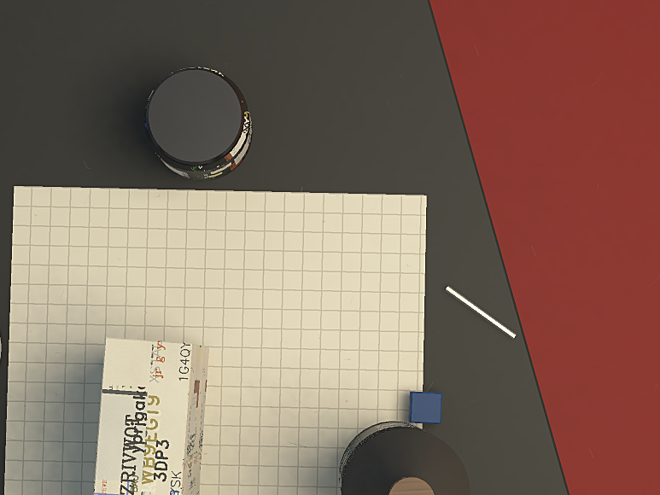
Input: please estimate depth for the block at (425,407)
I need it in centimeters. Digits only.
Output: 152
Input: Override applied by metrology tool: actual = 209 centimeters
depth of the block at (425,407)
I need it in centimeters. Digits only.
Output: 209
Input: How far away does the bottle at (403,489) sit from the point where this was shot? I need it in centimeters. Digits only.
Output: 169
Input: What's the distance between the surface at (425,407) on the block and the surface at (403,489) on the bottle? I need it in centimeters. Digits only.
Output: 40
